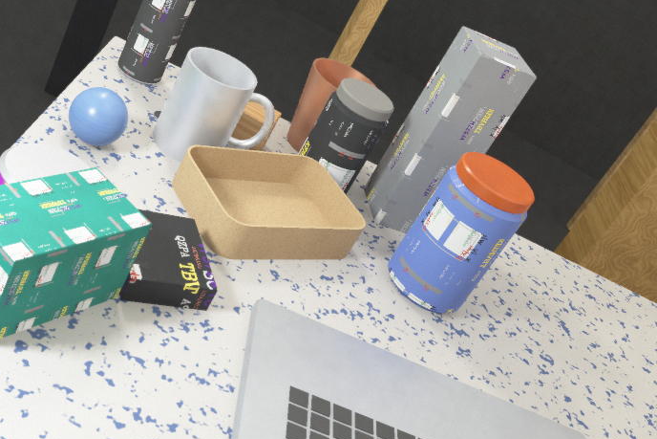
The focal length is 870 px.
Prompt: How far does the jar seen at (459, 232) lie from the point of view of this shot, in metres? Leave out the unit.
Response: 0.835

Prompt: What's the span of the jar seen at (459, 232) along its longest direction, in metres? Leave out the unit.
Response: 0.164

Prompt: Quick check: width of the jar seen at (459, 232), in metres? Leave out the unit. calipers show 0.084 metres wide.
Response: 0.084

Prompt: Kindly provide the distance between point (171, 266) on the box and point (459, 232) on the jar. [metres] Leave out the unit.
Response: 0.287

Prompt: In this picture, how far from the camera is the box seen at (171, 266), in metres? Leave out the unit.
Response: 0.714

